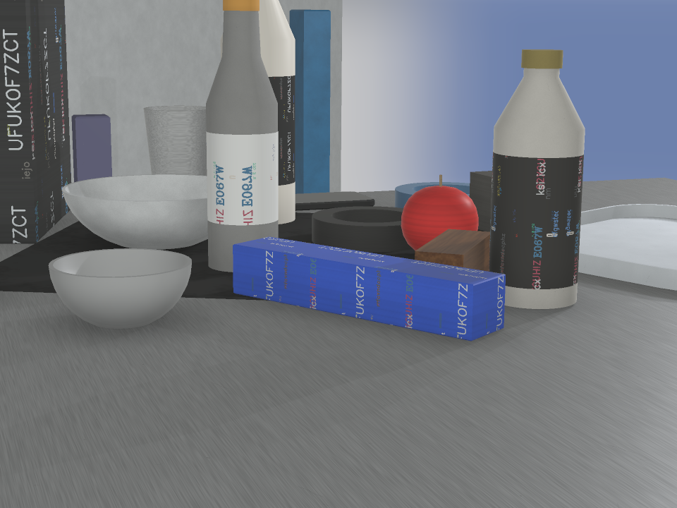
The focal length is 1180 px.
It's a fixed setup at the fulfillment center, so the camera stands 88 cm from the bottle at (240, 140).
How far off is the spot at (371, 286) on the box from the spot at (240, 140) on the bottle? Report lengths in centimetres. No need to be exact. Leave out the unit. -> 19
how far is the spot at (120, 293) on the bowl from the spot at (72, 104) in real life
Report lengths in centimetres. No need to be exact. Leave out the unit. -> 342
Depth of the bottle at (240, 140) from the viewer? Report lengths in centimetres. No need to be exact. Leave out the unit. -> 88
